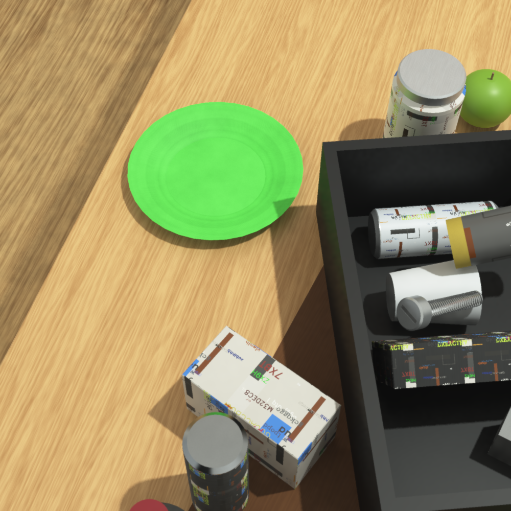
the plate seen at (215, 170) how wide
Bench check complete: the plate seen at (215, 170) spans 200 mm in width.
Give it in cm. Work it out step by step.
True size = 20.0 cm (given)
No estimate is needed, so the answer is 20.0 cm.
